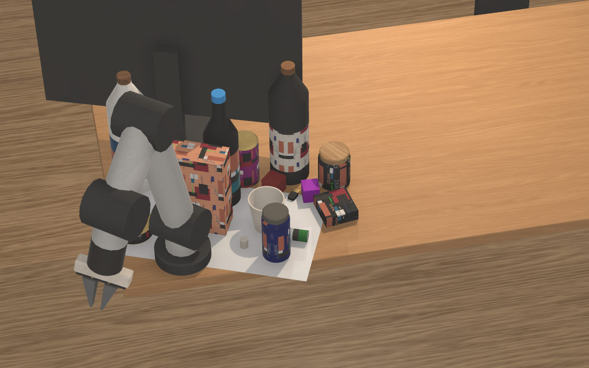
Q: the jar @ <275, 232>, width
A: 0.06m
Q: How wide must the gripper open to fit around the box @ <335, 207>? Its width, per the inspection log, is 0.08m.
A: 0.08m
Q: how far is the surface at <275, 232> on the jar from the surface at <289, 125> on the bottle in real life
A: 0.25m
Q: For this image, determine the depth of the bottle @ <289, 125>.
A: 3.63m
